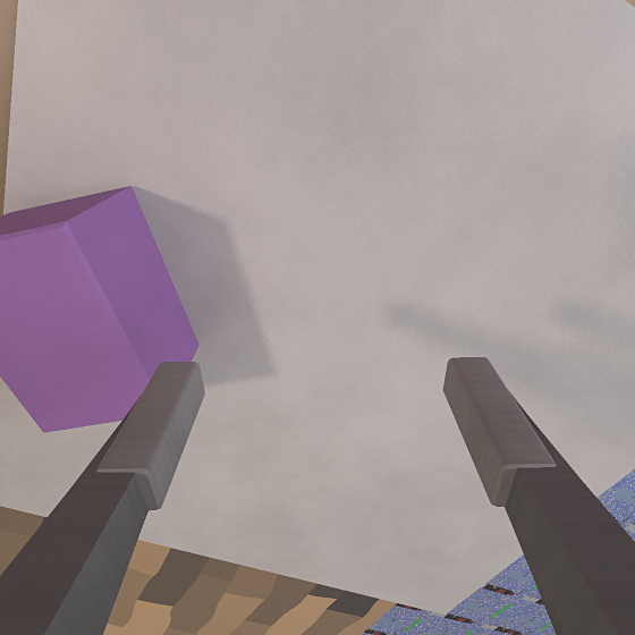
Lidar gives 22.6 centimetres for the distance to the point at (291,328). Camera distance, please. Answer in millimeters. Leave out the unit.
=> 226
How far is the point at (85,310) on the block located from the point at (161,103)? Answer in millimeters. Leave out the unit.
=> 92
